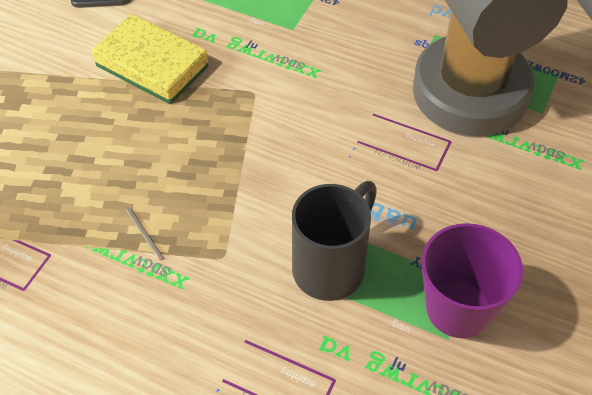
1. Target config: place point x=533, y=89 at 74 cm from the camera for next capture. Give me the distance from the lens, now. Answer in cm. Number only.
97
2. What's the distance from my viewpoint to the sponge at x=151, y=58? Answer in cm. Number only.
96
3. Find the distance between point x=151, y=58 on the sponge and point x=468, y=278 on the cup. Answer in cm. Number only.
41.4
